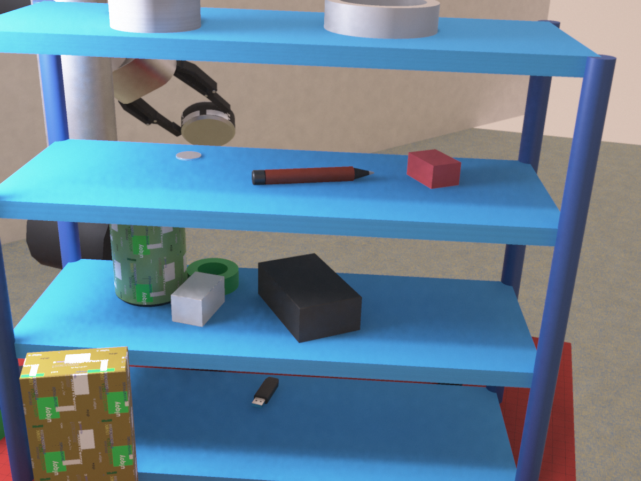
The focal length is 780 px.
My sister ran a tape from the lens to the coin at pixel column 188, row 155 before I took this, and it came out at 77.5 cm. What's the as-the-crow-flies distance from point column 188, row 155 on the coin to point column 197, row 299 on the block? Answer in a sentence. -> Measured point to point, point column 188, row 155 on the coin and point column 197, row 299 on the block are 14.6 cm apart.
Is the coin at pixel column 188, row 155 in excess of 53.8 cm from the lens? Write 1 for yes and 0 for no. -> 1
